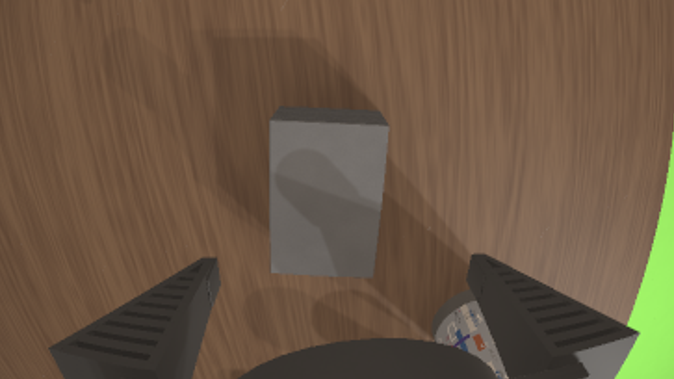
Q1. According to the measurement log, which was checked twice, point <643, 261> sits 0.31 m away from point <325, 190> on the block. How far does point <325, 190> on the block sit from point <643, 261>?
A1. 0.31 m

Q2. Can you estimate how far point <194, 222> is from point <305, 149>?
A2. about 0.113 m

